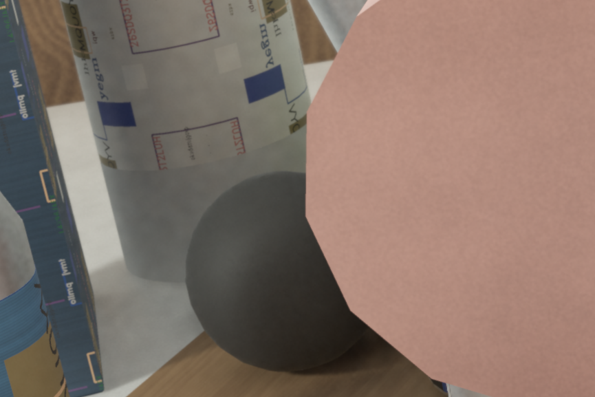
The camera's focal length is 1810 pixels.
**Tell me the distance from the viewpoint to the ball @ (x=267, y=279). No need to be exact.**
The ball @ (x=267, y=279) is at a depth of 19 inches.

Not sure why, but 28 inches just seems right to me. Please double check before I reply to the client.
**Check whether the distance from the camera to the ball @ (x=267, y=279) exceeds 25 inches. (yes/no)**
No.

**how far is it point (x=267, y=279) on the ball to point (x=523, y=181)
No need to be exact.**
Point (x=267, y=279) on the ball and point (x=523, y=181) are 8 inches apart.

